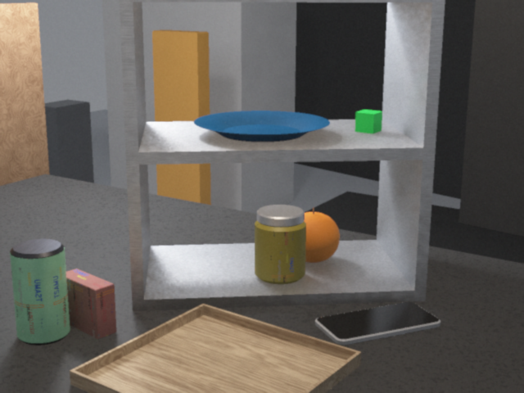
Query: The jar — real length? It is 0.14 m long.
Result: 0.14 m end to end.
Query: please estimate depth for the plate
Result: It's 1.451 m away.
